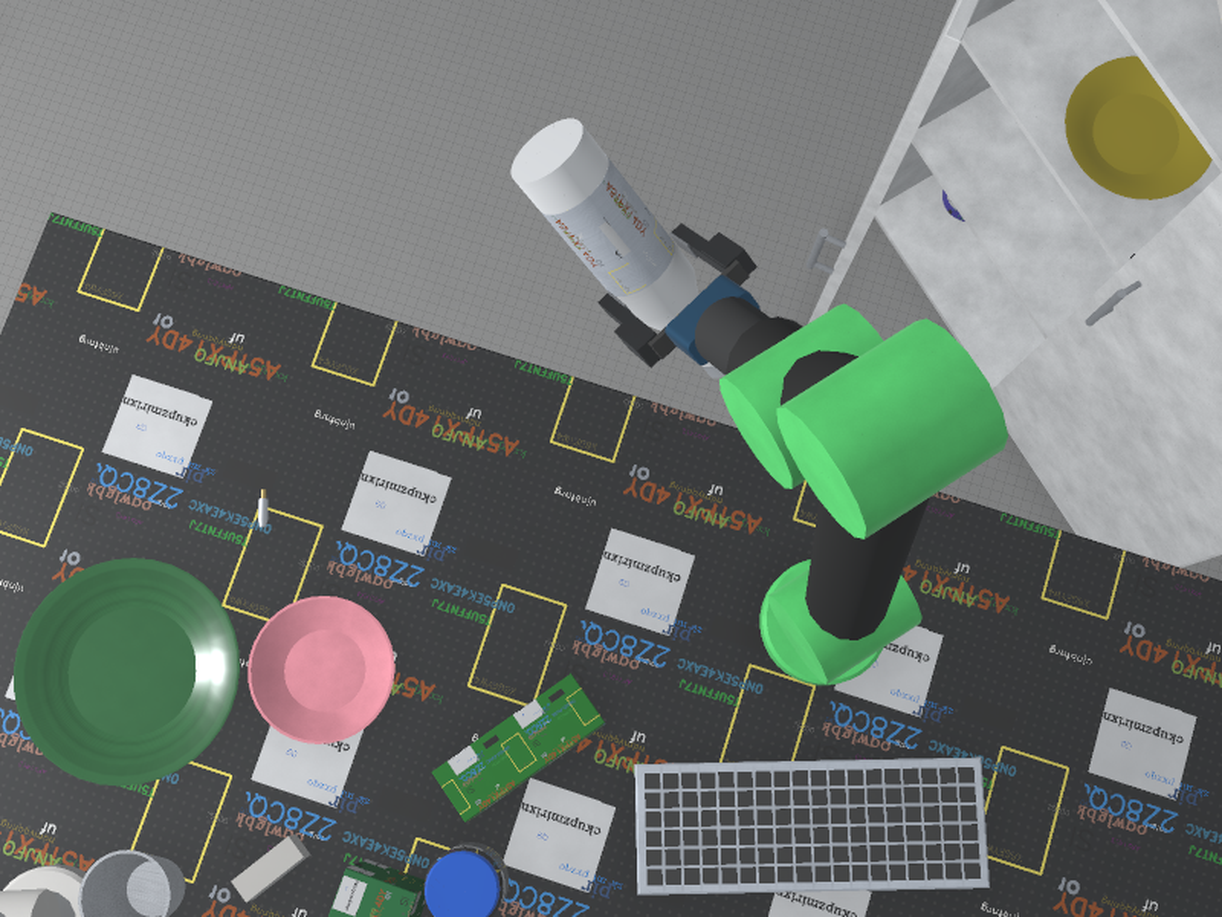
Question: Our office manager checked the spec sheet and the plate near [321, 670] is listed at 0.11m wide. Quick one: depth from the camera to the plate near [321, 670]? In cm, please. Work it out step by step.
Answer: Actual size = 11.0 cm (your figure)
Opposite edges: (248, 670), (393, 670)
Apparent size = 393 - 248 = 145 px
Focal length ≈ 1500 px
Depth = focal length · actual size / apparent size = 1500 · 11.0 / 145 = 113.8 cm
